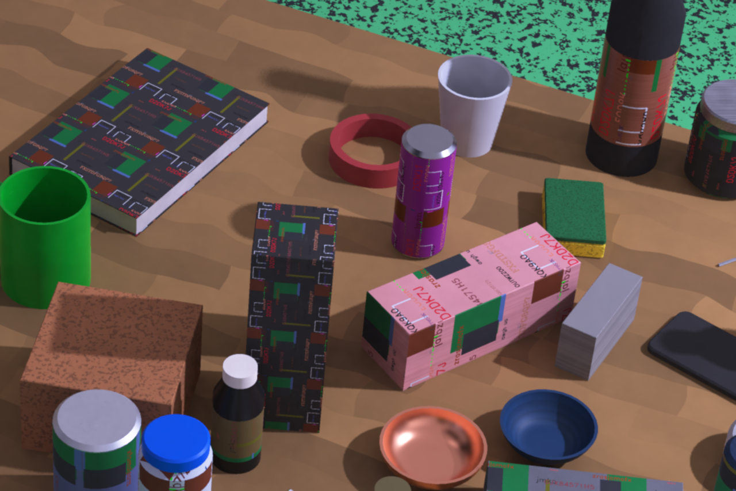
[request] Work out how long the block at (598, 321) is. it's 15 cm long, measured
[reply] 15 cm.
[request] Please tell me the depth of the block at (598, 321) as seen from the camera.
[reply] 279 cm.
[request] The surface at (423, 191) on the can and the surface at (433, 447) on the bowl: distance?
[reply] Straight line: 35 cm.
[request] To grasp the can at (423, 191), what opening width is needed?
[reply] 7 cm
